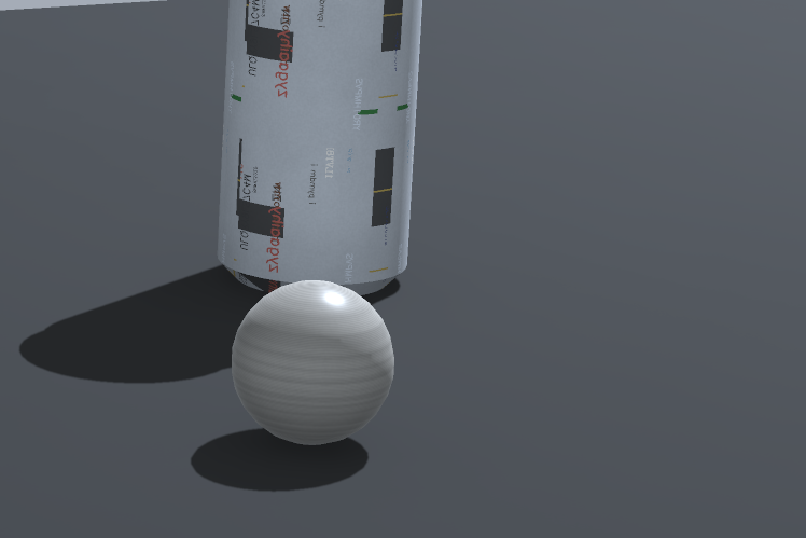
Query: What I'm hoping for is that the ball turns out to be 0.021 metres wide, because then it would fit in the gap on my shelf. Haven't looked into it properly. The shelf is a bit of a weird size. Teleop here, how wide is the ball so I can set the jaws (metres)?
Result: ~0.042 metres
